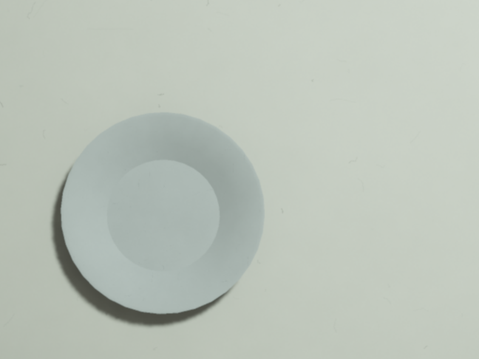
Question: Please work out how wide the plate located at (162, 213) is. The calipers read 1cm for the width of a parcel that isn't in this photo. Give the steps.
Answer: Depth: about 88.4 cm
Endpoints: (72, 167), (253, 258)
Size in the image = sqrt((253 - 72)^2 + (258 - 167)^2) = 203 px
Focal length: about 1120 px
Actual size = depth * size in the image / focal length = 88.4 * 203 / 1120 = 16.0 cm
